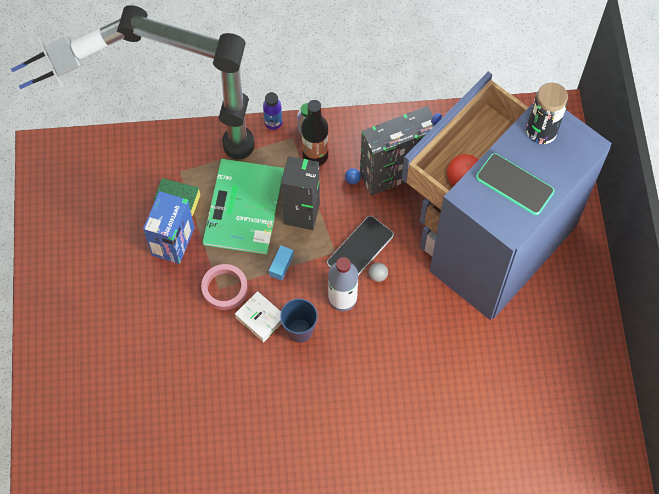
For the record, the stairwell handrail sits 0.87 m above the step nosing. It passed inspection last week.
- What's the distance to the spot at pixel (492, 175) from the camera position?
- 2.53 m.
